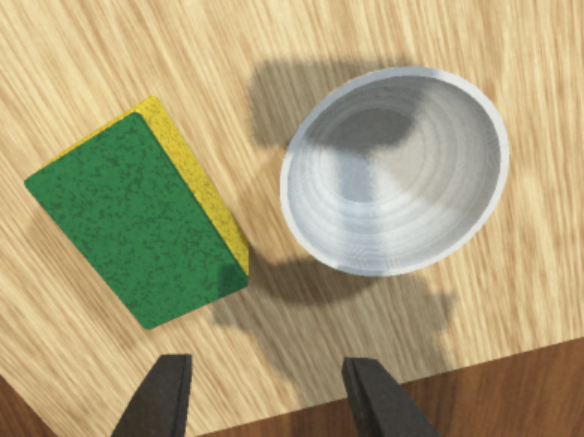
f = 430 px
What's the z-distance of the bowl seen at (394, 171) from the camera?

Approximately 21 cm

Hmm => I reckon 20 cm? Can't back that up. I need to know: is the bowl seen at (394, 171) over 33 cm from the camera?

No

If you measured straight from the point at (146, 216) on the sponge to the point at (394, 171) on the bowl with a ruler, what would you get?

Approximately 12 cm

